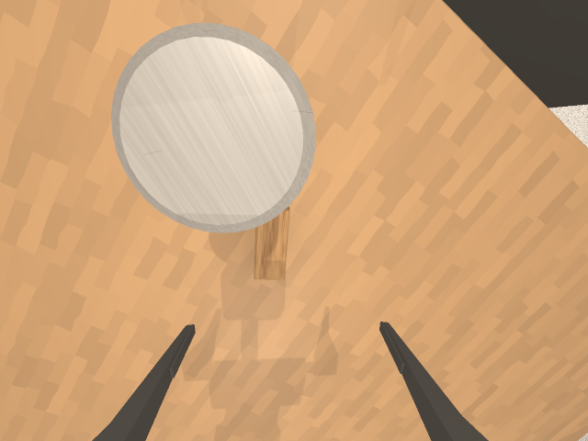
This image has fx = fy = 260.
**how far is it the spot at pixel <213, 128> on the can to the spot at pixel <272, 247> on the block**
My estimate is 145mm.

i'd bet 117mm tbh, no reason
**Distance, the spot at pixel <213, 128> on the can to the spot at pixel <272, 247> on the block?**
Just about 145mm.

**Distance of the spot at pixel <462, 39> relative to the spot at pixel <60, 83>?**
About 278mm.

